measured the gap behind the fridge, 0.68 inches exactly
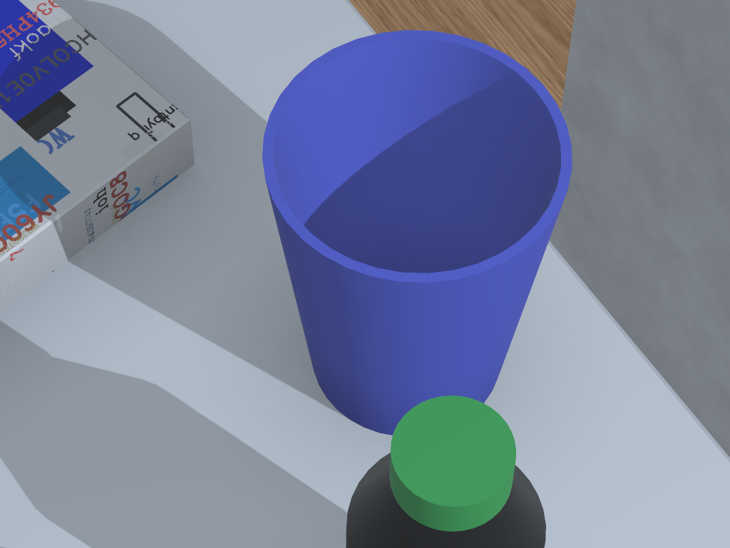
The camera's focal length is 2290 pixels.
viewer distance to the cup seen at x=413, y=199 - 27 inches
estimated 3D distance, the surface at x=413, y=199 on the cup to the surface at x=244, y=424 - 3 inches
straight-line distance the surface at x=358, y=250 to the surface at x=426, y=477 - 7 inches
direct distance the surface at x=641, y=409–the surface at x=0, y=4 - 10 inches
